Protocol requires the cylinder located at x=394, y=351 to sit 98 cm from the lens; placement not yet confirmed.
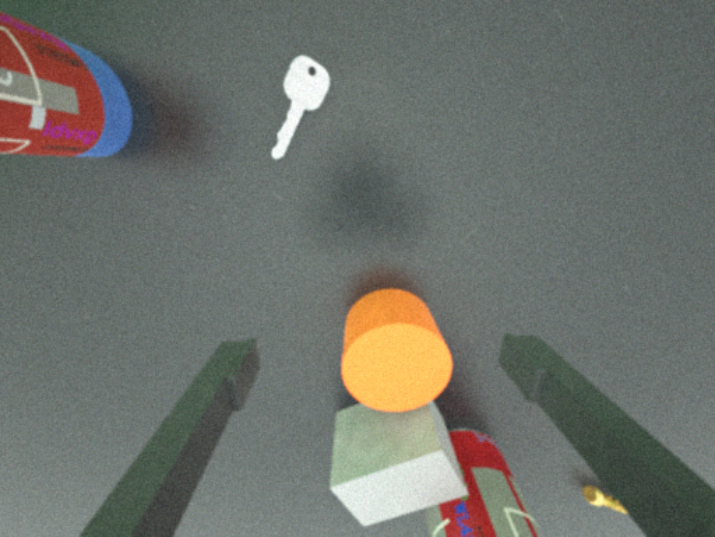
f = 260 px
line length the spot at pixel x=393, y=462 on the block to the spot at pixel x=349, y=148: 17 cm.
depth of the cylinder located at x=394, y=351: 13.1 cm.
